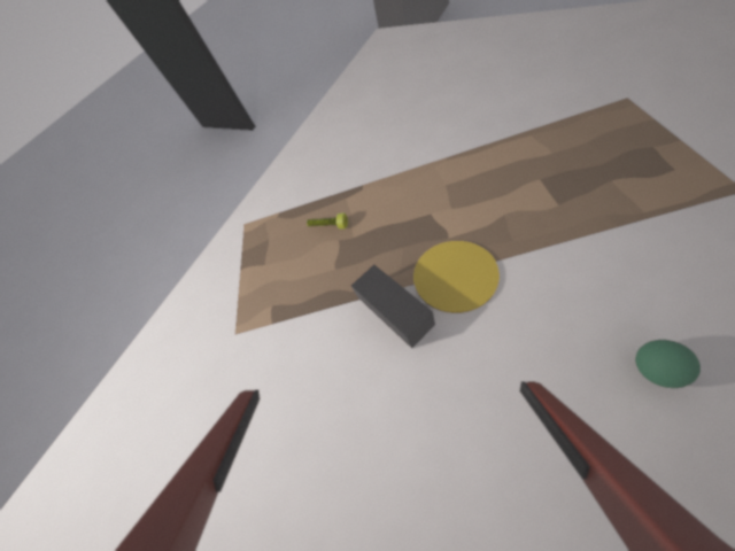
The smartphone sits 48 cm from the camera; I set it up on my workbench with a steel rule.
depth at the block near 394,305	33.9 cm.
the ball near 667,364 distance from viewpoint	24.9 cm.
